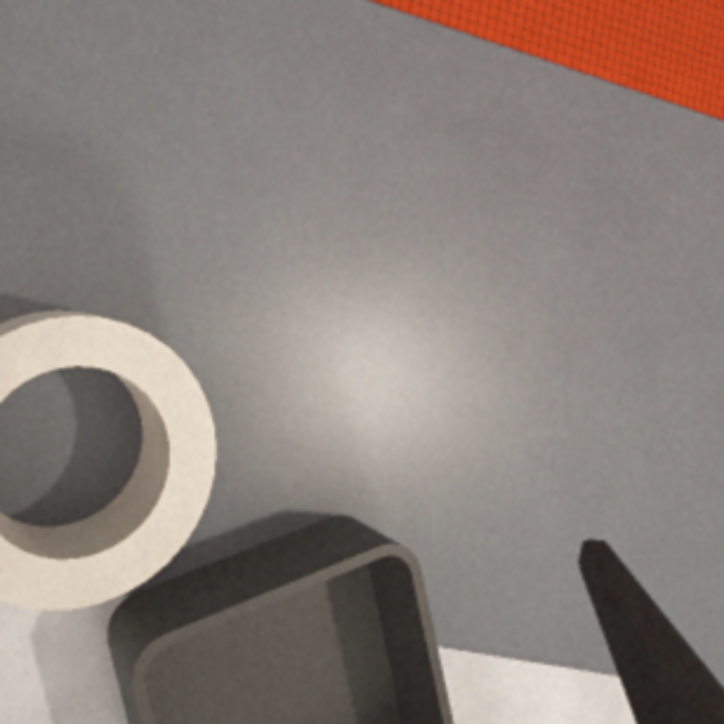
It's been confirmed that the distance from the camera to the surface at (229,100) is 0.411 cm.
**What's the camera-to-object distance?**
I think there's been a mix-up: it looks like 0.411 m, not 0.411 cm.

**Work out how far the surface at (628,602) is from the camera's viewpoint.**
about 0.136 m

